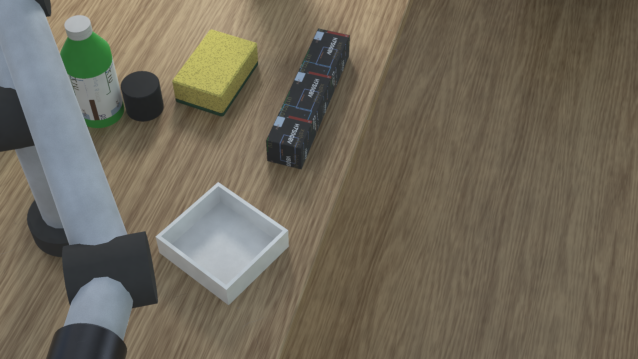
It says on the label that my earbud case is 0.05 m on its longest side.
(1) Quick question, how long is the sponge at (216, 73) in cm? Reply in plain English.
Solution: The overall length of the sponge at (216, 73) works out to 11.5cm.
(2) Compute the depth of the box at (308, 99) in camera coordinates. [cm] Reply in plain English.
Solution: The box at (308, 99) sits 111.5cm from the camera.
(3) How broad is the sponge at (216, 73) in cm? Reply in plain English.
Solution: The sponge at (216, 73) measures 7.9cm across.
